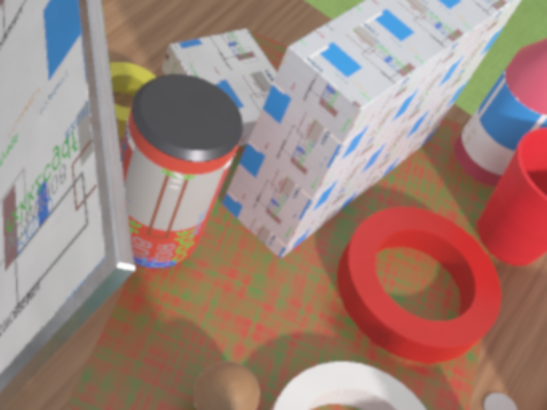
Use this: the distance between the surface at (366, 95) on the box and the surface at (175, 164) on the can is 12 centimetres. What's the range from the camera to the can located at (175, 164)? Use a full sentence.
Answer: The depth of the can located at (175, 164) is 55.7 centimetres.
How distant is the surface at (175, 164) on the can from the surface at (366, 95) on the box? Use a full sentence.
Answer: A straight line from the surface at (366, 95) on the box to the surface at (175, 164) on the can would be 12 centimetres long.
